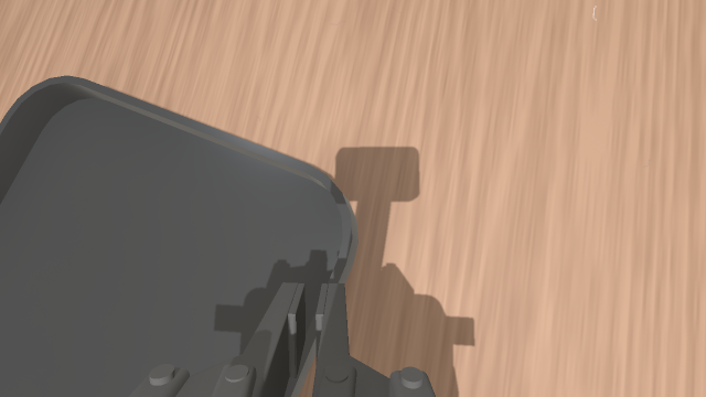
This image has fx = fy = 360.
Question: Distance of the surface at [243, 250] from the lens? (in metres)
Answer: approx. 0.192 m

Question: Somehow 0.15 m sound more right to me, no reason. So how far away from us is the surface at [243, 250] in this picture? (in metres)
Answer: approx. 0.192 m

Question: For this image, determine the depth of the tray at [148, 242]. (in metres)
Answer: approx. 0.201 m

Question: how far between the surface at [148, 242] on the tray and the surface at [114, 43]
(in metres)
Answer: approx. 0.138 m

